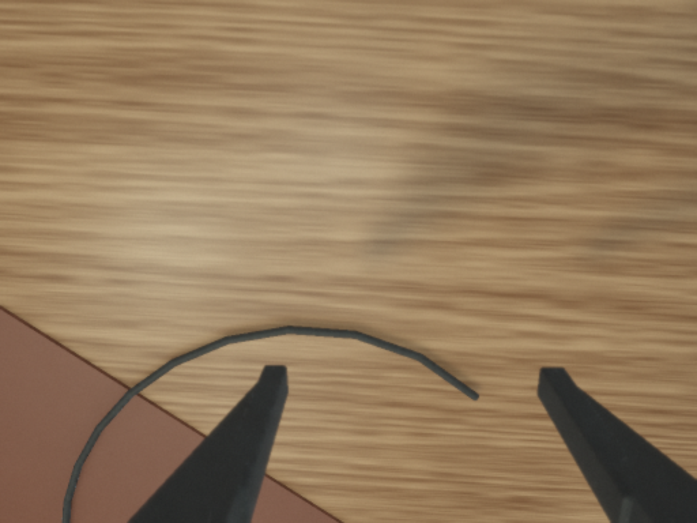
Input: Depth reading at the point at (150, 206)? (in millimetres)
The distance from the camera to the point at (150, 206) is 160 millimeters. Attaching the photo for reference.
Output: 160 millimeters
